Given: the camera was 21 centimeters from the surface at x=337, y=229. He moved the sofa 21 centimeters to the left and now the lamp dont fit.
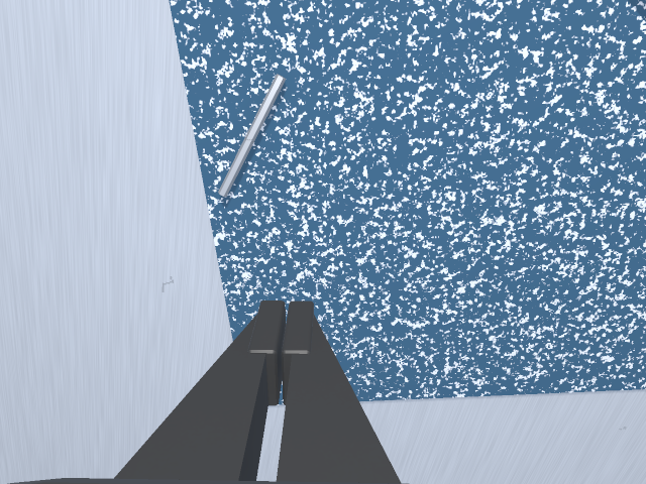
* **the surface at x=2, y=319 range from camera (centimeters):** 23.7
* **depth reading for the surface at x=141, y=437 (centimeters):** 26.8
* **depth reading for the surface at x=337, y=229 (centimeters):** 21
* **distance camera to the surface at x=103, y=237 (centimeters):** 21.7
